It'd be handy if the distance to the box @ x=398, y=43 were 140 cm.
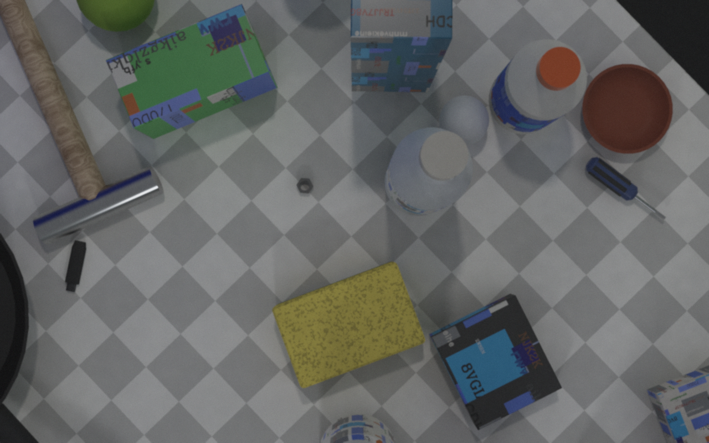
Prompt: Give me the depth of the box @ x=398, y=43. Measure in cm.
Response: 60.1 cm.

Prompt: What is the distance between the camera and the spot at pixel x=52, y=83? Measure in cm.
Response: 76.6 cm.

